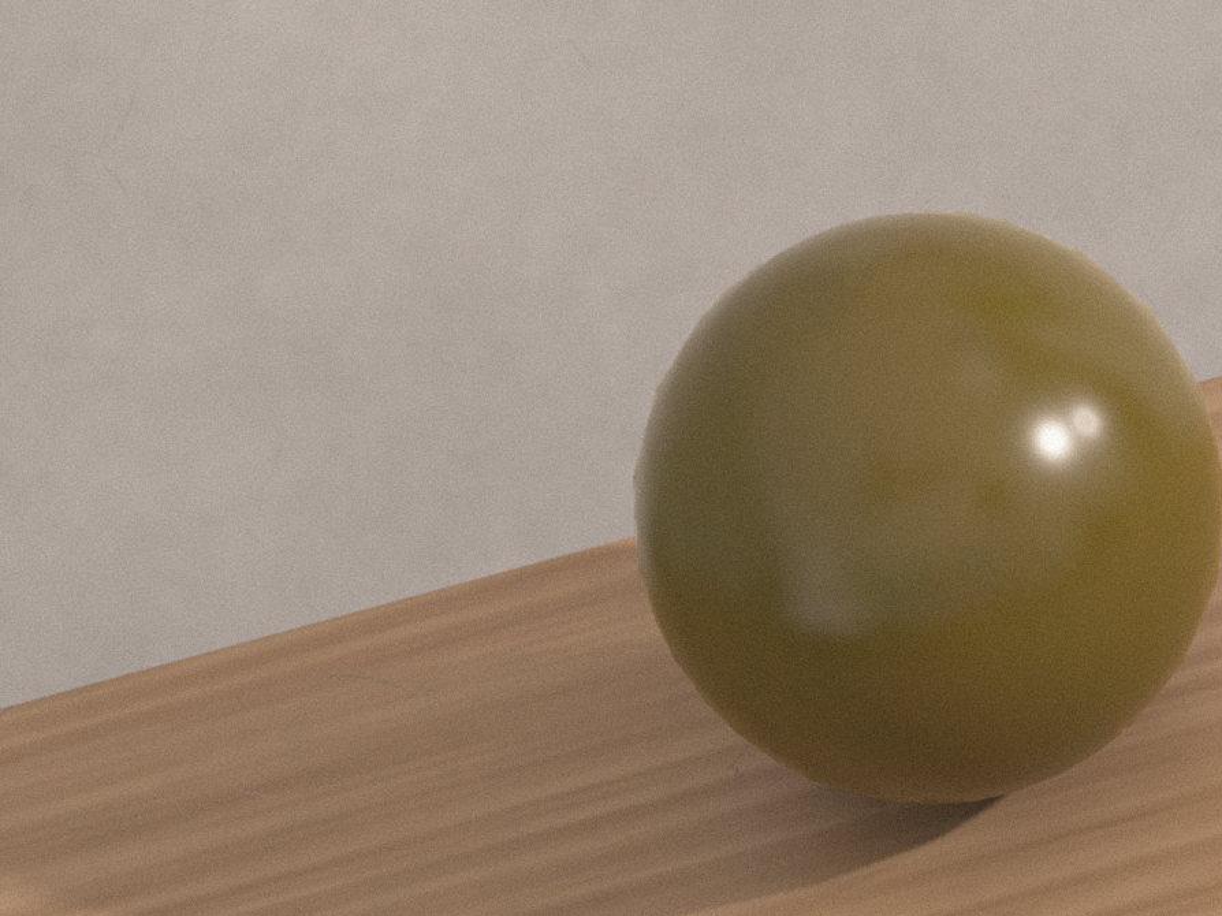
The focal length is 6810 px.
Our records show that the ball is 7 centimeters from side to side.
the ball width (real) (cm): 7
